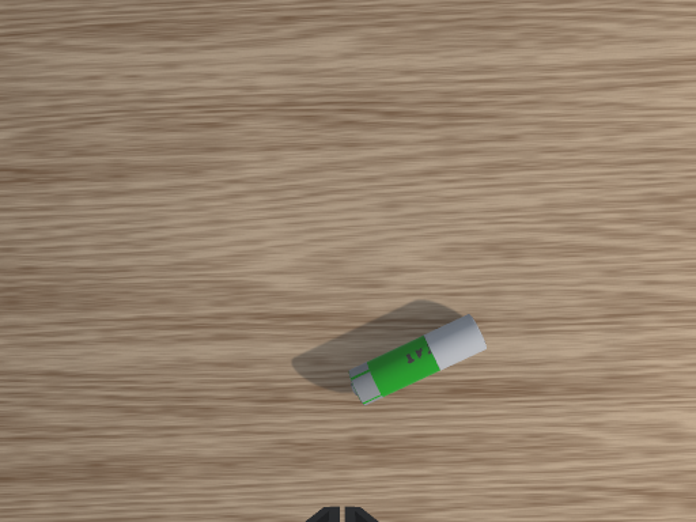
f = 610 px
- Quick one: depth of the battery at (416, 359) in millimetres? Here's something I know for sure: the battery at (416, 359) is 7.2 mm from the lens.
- That 7.2 mm doesn't fit this picture. I'd estimate 221 mm.
